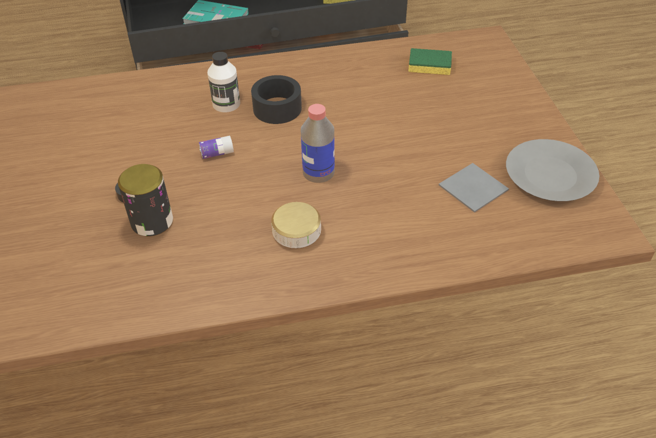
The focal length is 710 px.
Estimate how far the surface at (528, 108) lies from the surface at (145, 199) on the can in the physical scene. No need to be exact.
approx 80 centimetres
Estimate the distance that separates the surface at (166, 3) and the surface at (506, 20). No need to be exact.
Just about 136 centimetres.
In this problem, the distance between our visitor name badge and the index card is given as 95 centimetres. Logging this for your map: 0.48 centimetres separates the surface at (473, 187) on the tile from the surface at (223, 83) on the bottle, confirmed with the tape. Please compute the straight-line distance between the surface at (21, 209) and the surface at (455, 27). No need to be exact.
About 201 centimetres apart.
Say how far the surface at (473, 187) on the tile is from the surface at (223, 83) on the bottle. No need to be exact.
0.48 centimetres can't be right. It looks like about 53 centimetres.
